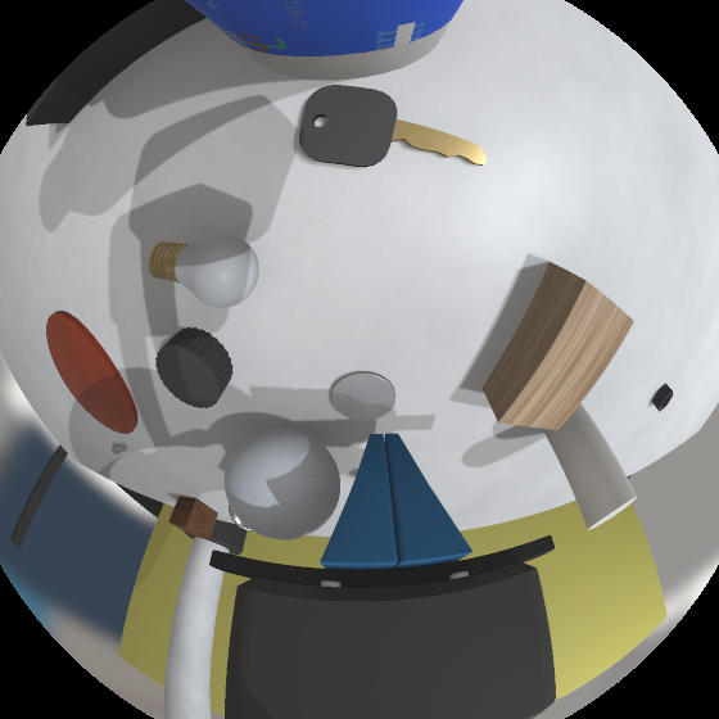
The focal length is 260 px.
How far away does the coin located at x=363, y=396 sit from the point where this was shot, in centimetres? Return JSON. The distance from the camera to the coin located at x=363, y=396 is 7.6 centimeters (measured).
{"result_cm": 7.6}
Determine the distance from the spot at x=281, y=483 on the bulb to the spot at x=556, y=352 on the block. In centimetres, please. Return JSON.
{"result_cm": 7.6}
